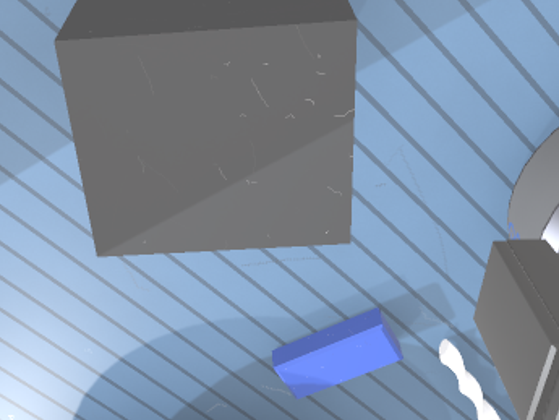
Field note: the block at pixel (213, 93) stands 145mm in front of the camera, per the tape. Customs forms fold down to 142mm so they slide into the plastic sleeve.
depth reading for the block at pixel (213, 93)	145mm
